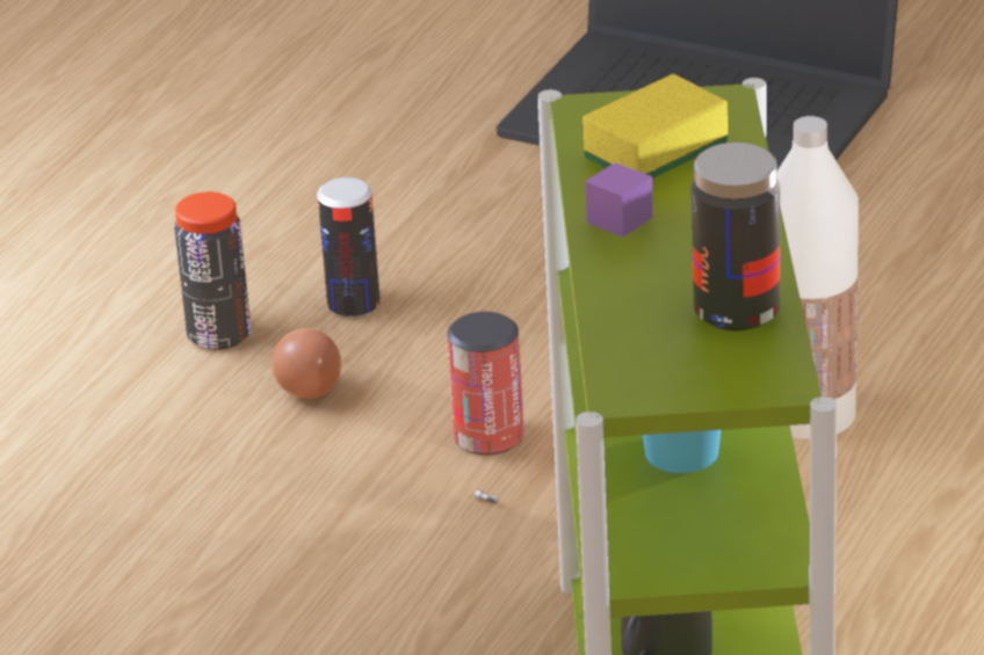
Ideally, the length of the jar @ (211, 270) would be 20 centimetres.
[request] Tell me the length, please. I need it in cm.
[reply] 16 centimetres
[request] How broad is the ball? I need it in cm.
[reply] 7 centimetres
